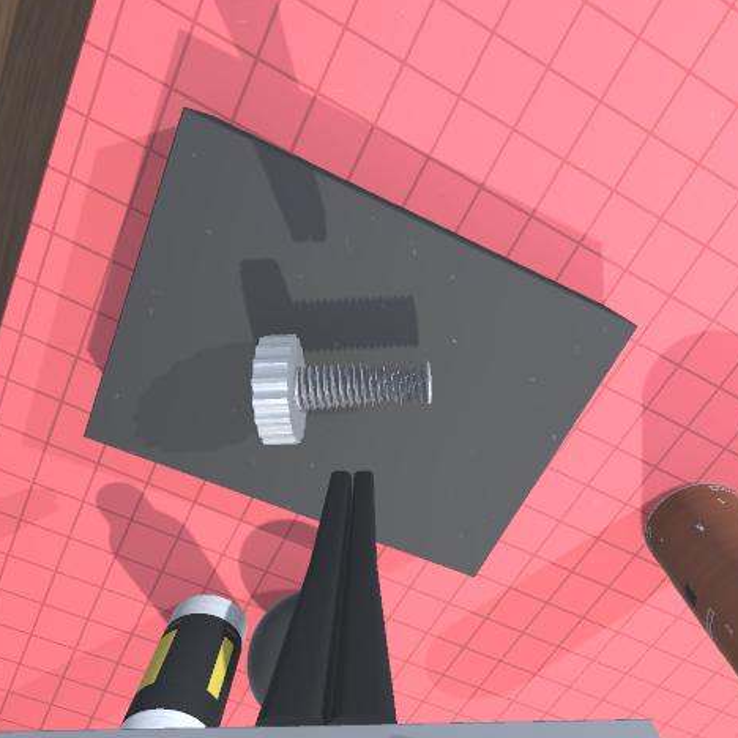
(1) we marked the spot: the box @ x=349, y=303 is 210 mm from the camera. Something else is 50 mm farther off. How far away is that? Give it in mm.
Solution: 260
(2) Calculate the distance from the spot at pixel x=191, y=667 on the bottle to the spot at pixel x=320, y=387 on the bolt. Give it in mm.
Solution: 181
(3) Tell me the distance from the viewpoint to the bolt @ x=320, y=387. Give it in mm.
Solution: 196
